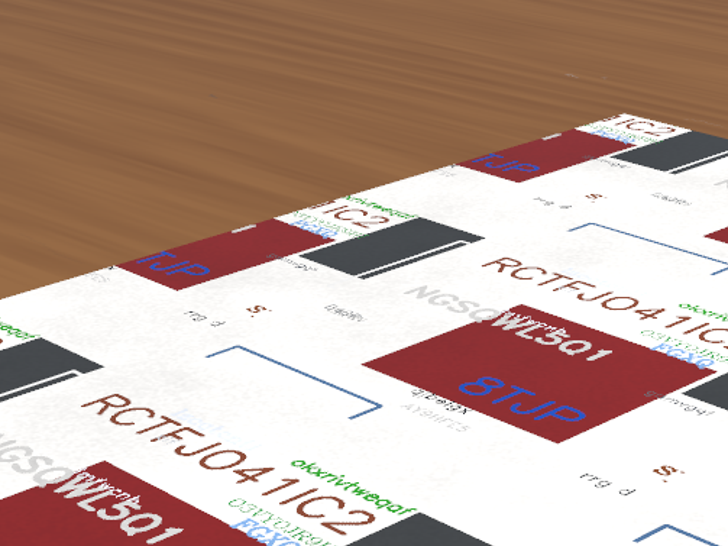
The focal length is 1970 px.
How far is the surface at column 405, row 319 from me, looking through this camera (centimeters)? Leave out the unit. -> 29.5
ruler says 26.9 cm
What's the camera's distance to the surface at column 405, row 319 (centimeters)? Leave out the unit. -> 26.9
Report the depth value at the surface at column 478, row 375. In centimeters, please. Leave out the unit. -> 25
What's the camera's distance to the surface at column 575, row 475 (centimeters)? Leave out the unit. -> 22.3
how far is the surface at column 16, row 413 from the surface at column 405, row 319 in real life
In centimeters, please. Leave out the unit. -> 5.7
